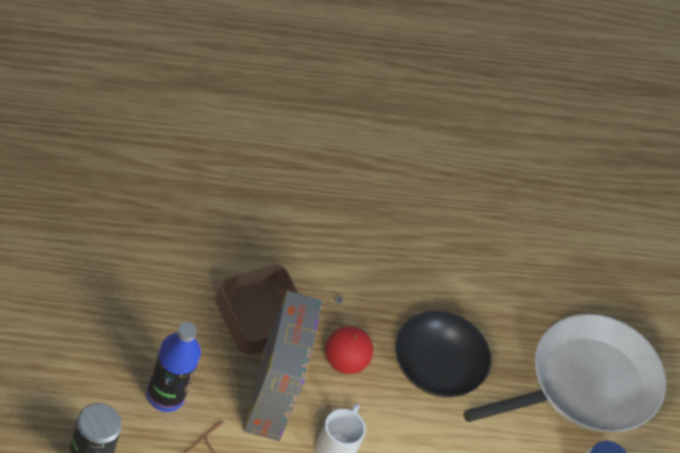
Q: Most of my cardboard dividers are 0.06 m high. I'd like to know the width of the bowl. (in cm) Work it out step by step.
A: Depth: about 449.8 cm
Endpoints: (395, 354), (490, 354)
Size in pixels = 490 - 395 = 95 px
Focal length: about 2570 px
True size = depth * size in pixels / focal length = 449.8 * 95 / 2570 = 16.6 cm
